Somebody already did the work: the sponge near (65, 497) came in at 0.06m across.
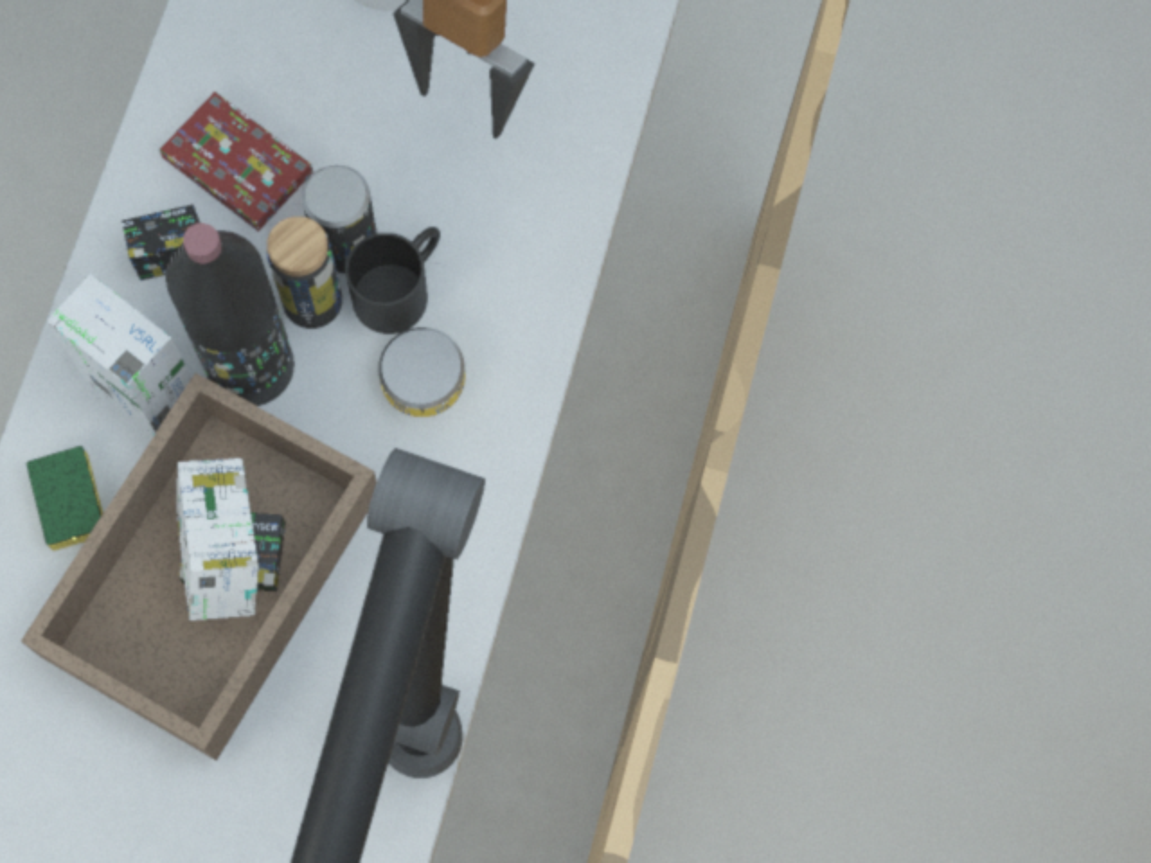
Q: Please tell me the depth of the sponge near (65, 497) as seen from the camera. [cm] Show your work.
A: Real size ≈ 6.0 cm, as given
Endpoints: (36, 506), (97, 490)
Size in pixels = √((97 - 36)² + (506 - 490)²) = 63 px
Focal length ≈ 1870 px
Depth = focal length × real size / size in pixels = 1870 × 6.0 / 63 = 178.1 cm
